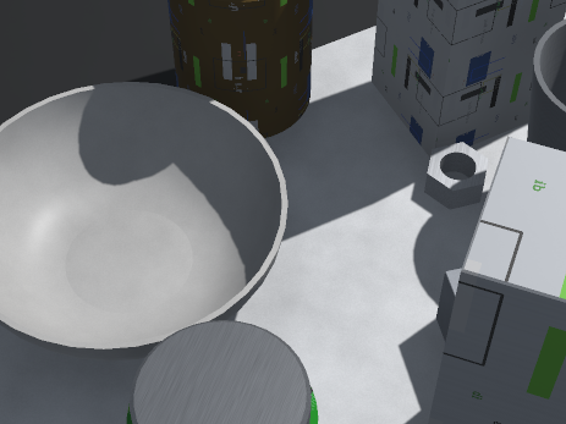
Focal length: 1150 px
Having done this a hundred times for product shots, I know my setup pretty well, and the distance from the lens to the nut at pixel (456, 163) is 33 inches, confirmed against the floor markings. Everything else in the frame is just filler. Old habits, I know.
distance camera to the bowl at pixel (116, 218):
32 inches.
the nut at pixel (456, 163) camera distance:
33 inches.
